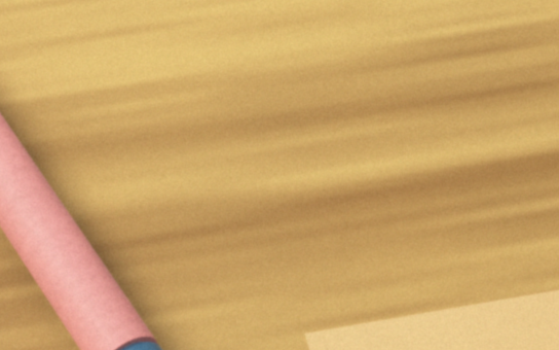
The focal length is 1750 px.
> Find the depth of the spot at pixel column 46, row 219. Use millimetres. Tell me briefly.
I'd say 232 mm.
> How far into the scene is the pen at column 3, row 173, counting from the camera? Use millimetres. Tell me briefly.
About 237 mm.
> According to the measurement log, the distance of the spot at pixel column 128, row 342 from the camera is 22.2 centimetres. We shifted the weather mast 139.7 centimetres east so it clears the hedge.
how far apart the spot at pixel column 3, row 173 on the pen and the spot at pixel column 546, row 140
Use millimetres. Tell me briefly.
It comes to 79 mm.
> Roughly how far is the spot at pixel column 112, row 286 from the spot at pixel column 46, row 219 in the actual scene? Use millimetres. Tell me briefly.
I get 14 mm.
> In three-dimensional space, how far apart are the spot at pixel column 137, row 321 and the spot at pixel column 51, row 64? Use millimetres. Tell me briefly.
Straight line: 53 mm.
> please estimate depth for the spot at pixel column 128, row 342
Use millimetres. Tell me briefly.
222 mm from the camera.
